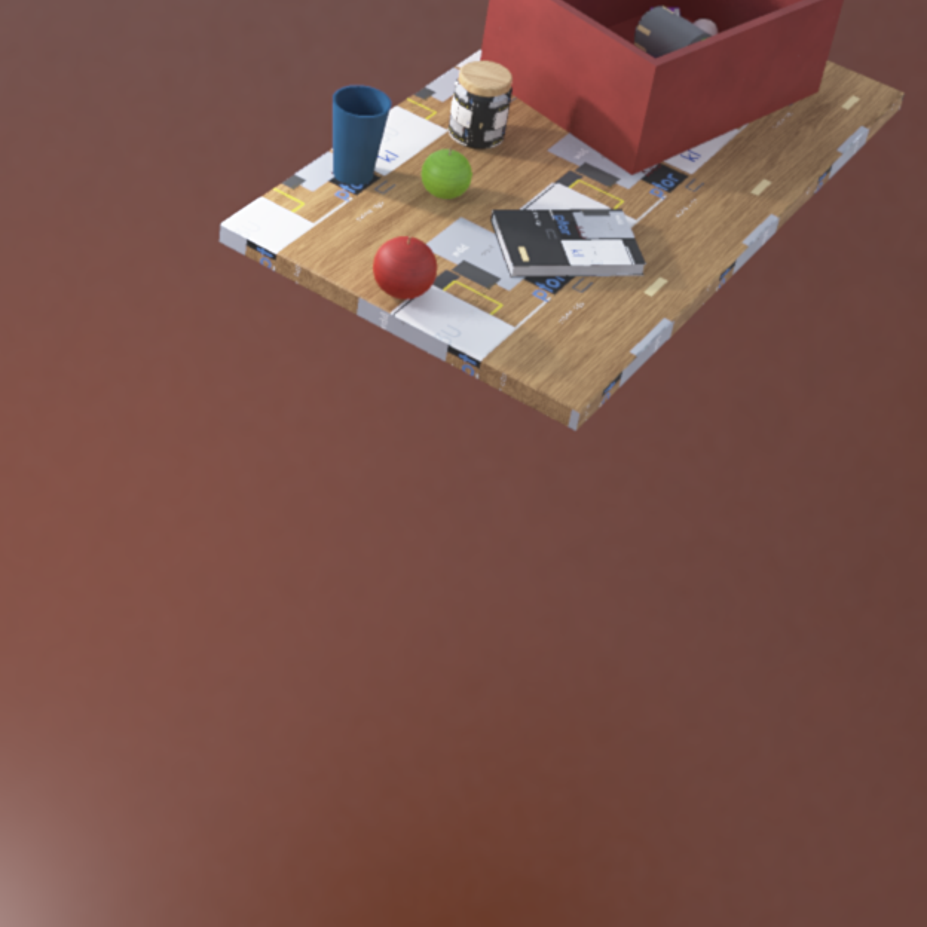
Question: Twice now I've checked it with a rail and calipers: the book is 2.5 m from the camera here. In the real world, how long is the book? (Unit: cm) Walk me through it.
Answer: Depth ≈ 250.0 cm (from the question)
Edges: (498, 243), (636, 243)
Apparent size = 636 − 498 = 138 px
Focal length ≈ 2000 px
Actual size = depth × apparent size ÷ focal length = 250.0 × 138 ÷ 2000 = 17.2 cm
